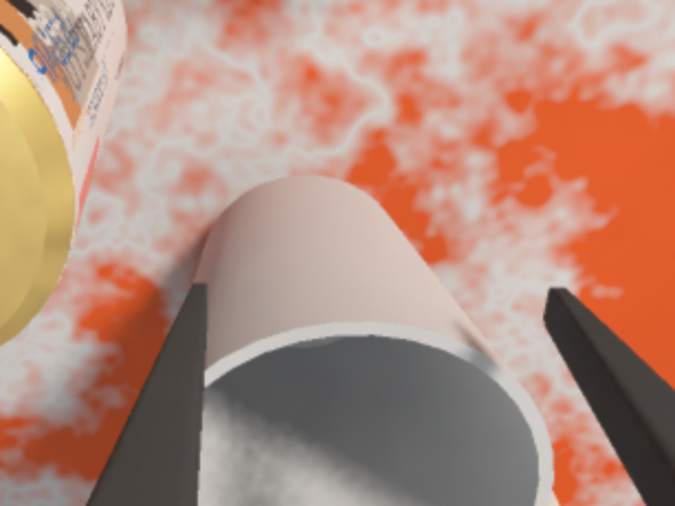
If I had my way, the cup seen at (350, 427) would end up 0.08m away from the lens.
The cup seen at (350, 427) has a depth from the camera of 0.258m.
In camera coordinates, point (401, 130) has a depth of 0.259m.
